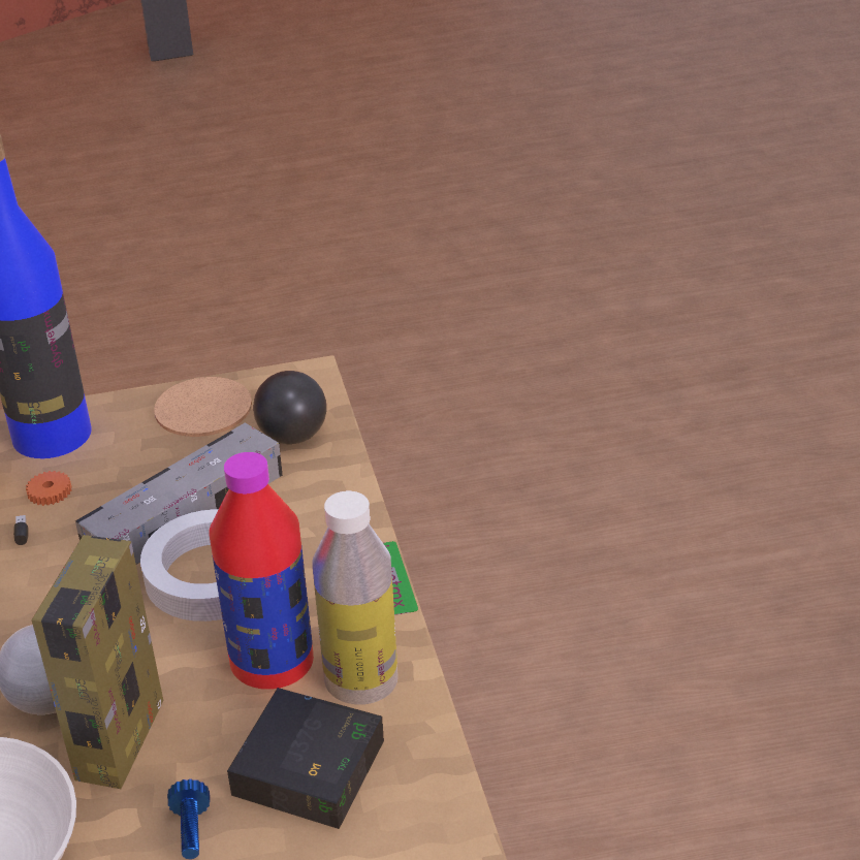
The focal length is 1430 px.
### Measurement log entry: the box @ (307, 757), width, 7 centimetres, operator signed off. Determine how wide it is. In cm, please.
7 cm

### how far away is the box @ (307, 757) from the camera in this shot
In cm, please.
79.6 cm

